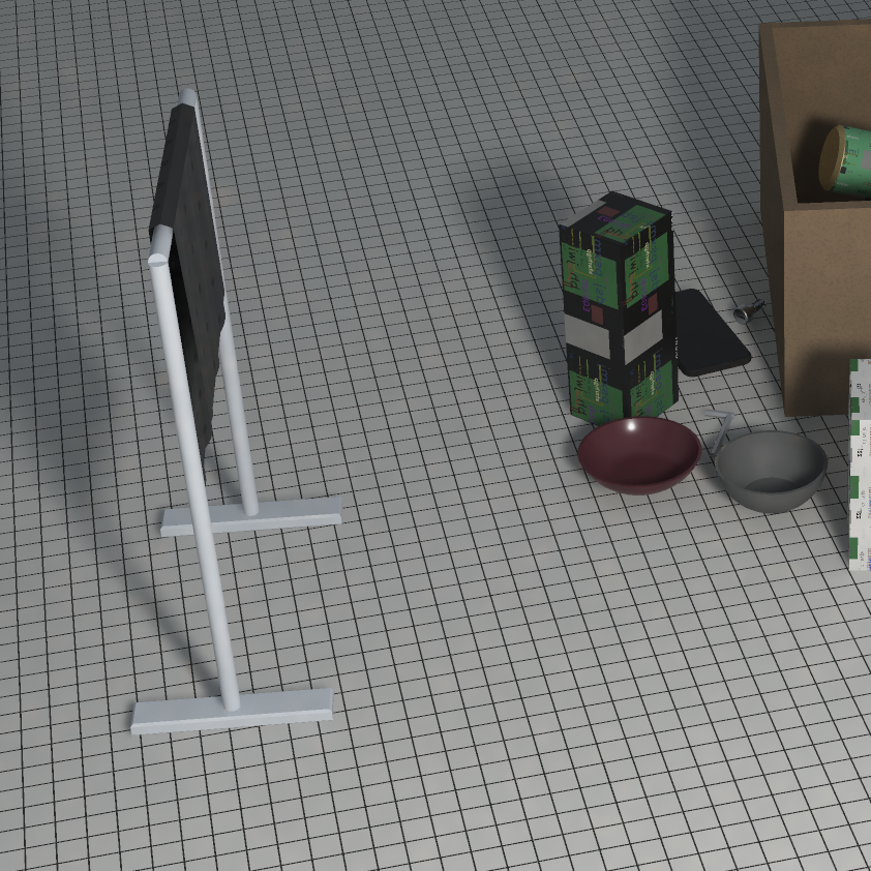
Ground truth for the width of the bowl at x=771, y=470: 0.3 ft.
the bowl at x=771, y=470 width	0.3 ft
